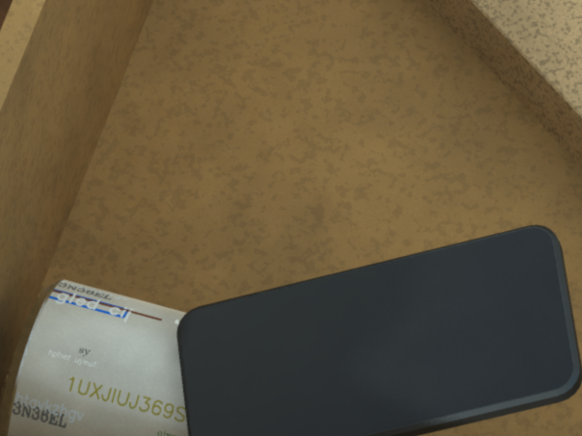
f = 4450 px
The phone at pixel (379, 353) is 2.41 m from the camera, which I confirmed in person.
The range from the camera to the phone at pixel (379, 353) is 2.41 m.
